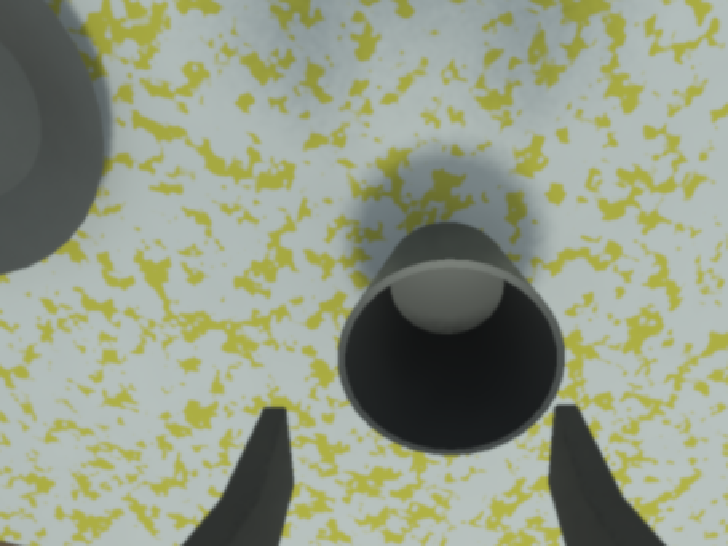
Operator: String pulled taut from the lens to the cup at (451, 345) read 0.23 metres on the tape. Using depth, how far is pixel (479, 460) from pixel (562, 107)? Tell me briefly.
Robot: Going straight from pixel (479, 460) to pixel (562, 107) covers 0.14 metres.
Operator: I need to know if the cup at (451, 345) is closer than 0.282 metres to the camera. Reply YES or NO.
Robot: YES
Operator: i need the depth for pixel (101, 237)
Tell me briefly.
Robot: The camera is separated from pixel (101, 237) by 0.237 metres.
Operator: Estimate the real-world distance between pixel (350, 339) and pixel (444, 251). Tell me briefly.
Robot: The segment joining pixel (350, 339) and pixel (444, 251) has a length of 0.036 metres.
